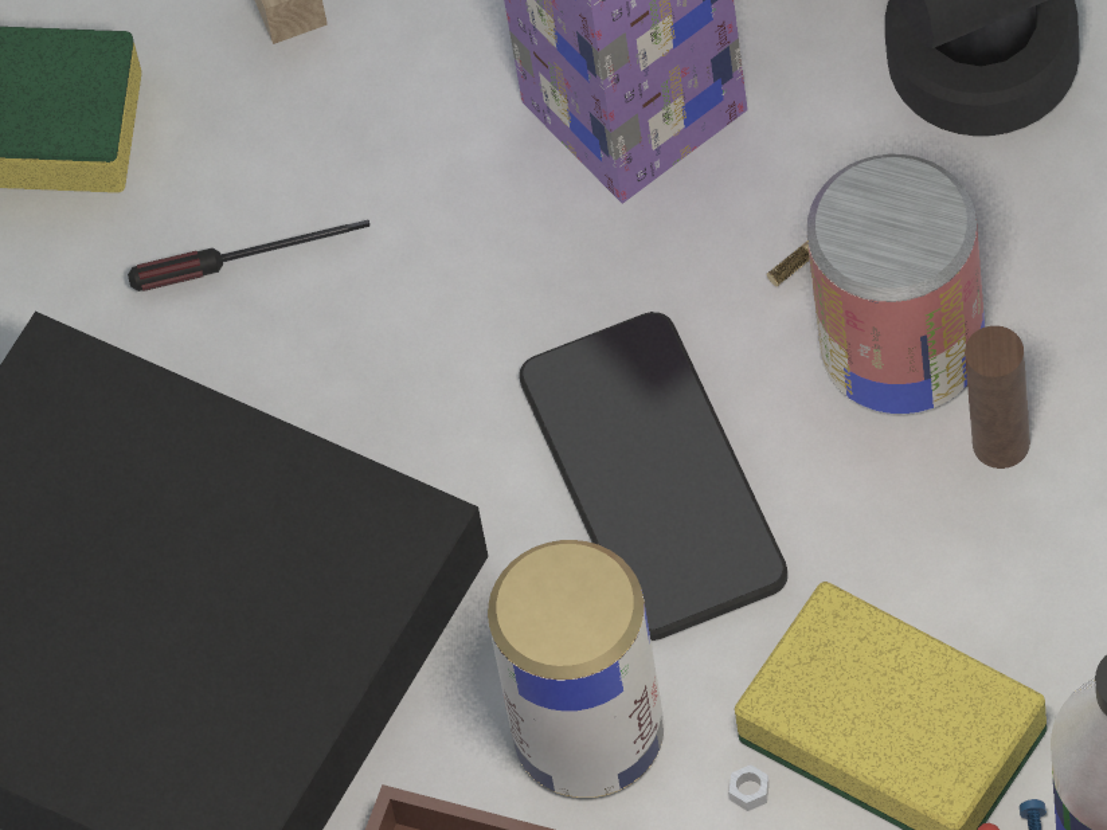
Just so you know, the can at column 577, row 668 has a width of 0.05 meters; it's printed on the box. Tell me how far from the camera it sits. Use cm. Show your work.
True span = 5.0 cm (given)
Edge pixels: (502, 683), (652, 653)
Span in the image = sqrt((652 - 502)^2 + (683 - 653)^2) = 153 px
Focal length: about 7560 px
Distance from the camera = focal length * true span / span in the image = 7560 * 5.0 / 153 = 247.1 cm
